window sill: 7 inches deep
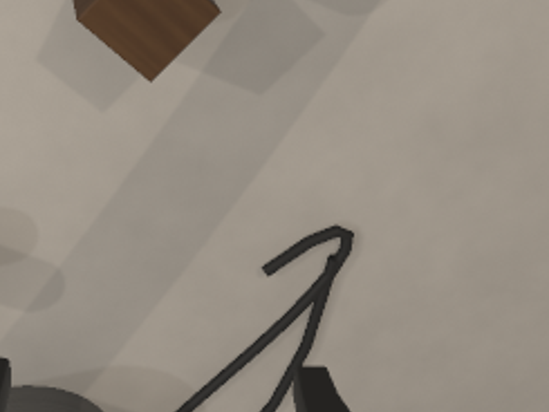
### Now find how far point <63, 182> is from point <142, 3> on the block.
4.3 inches.

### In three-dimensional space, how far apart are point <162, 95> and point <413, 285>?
7.4 inches.

